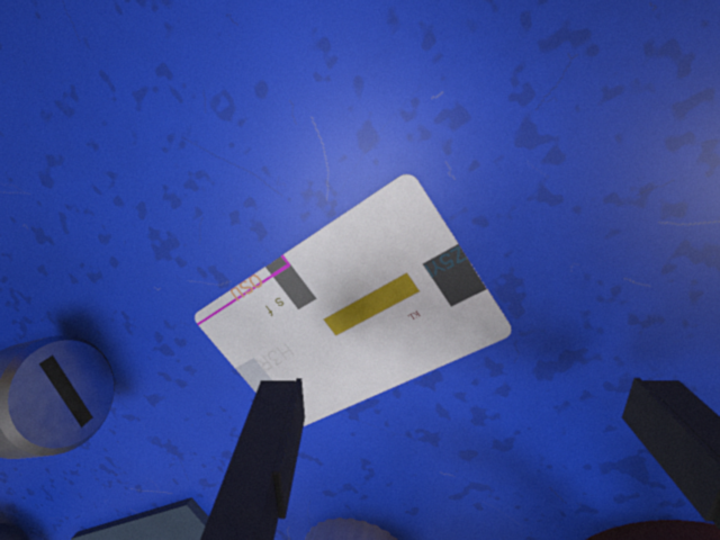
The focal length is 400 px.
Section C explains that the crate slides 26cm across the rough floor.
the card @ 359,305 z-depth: 11.7cm.
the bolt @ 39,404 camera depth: 12.3cm.
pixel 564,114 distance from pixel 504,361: 6.7cm.
